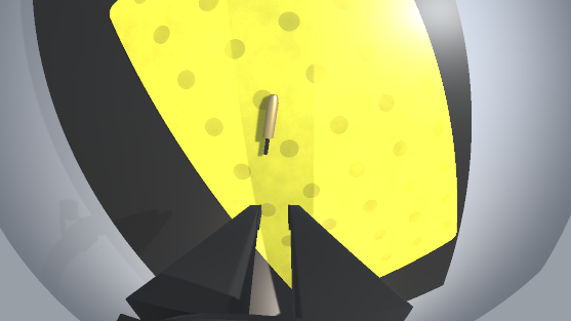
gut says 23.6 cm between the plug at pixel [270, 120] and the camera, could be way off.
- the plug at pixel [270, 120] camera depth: 20.4 cm
